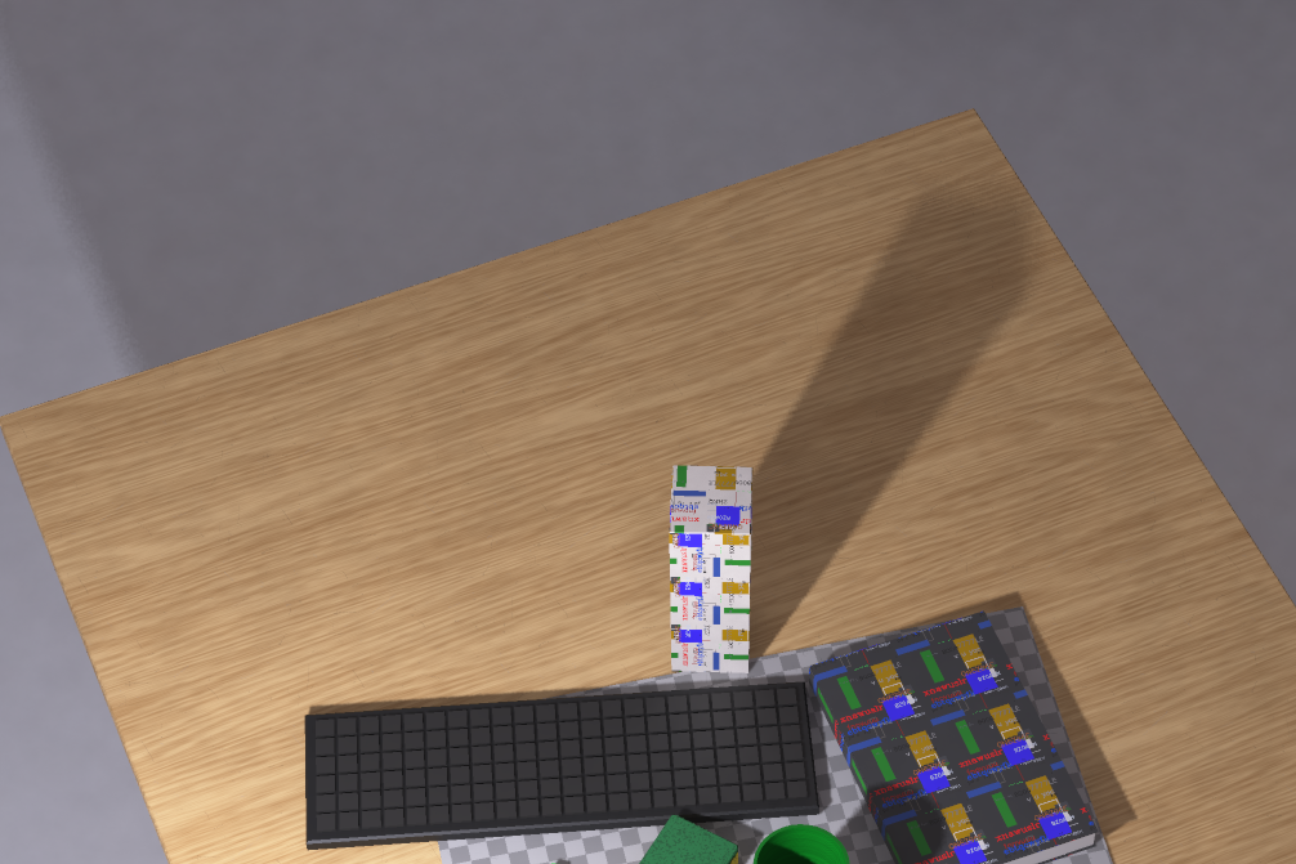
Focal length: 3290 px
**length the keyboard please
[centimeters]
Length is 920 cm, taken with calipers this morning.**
920 cm can't be right. It looks like about 43 cm.

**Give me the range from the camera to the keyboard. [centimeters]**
281 cm.

